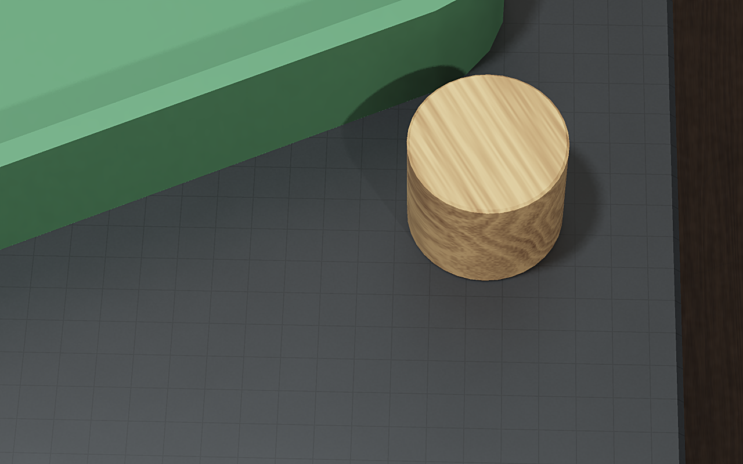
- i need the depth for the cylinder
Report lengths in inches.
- Around 30.5 inches
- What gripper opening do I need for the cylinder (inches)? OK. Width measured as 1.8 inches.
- 1.8 inches
